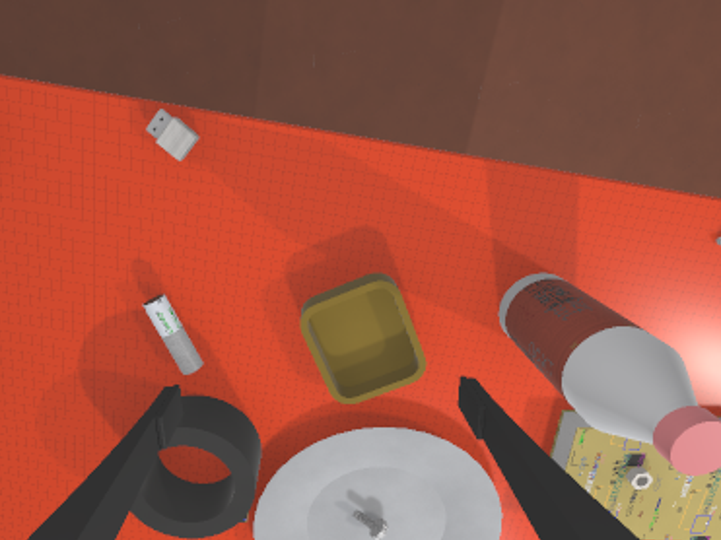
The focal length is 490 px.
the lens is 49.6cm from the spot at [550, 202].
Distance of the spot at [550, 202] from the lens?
Seen from the camera, the spot at [550, 202] lies at a depth of 49.6cm.
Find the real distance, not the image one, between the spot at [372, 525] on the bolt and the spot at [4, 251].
The direct distance between the spot at [372, 525] on the bolt and the spot at [4, 251] works out to 49.2cm.
